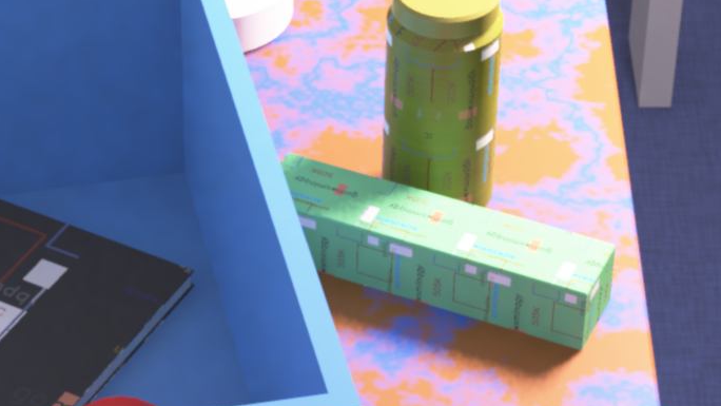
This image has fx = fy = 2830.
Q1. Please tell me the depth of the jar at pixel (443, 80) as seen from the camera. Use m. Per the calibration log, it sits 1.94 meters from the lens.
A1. 1.94 meters.

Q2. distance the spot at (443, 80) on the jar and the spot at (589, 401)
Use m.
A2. 0.24 meters.

